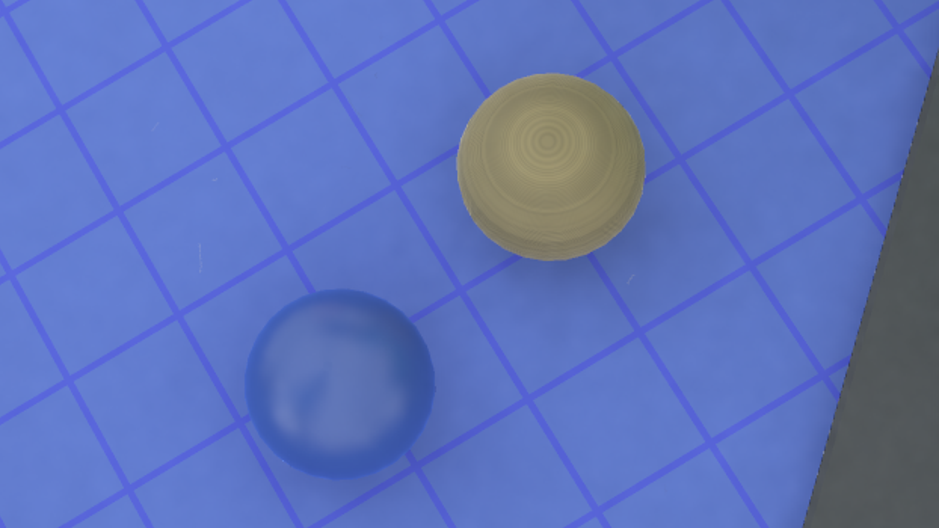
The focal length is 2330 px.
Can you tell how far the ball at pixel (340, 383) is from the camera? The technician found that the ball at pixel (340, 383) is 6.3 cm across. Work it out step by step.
Physical size ≈ 6.3 cm (from the question)
Endpoints: (245, 383), (434, 383)
Size in the image = 434 - 245 = 189 px
Depth = focal length · physical size / size in the image = 2330 · 6.3 / 189 = 77.7 cm
